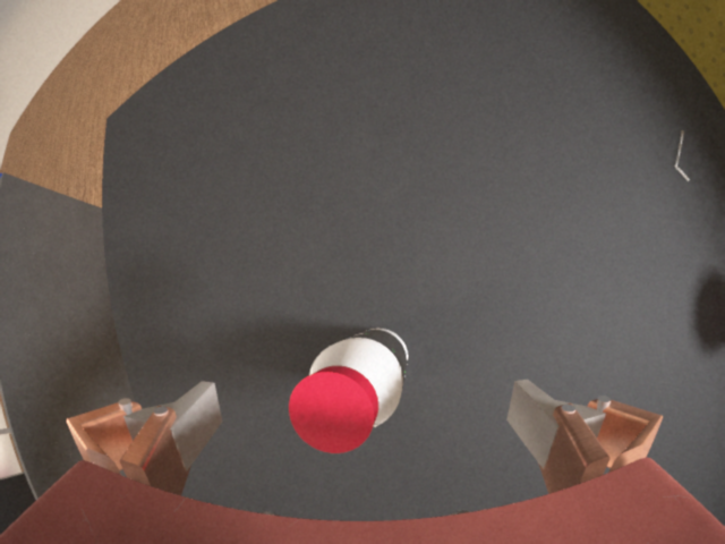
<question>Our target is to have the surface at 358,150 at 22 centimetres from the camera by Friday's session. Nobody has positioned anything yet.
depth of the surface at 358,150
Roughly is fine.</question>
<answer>25 centimetres.</answer>
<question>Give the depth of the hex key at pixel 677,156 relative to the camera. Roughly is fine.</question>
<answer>19 centimetres.</answer>
